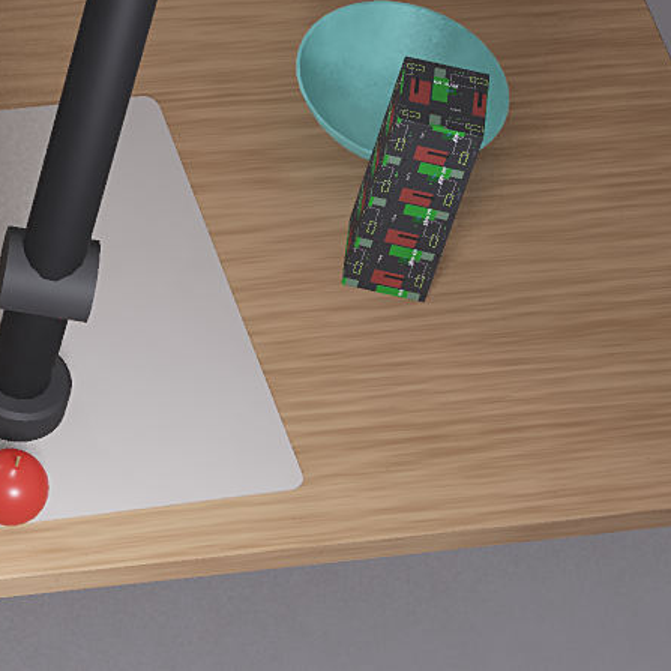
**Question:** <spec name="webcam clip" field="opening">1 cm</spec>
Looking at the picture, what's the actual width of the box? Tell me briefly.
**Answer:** The width of the box is 8 cm.

